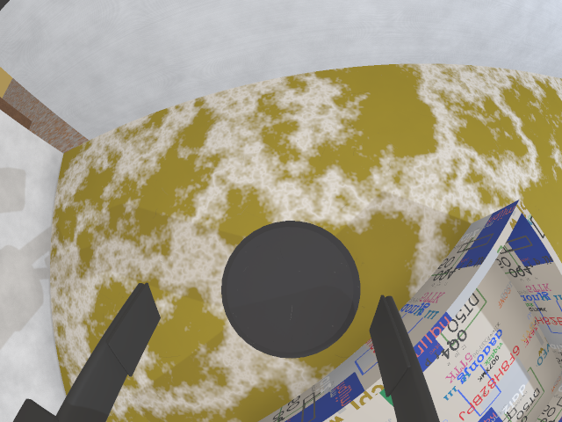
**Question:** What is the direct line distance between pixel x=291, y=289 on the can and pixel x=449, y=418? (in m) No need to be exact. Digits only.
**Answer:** 0.25

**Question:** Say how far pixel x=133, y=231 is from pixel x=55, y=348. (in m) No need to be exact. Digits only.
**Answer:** 0.25

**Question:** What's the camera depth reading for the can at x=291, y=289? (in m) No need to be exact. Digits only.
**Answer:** 0.11

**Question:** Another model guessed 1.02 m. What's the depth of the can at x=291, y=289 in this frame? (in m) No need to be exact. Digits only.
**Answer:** 0.11

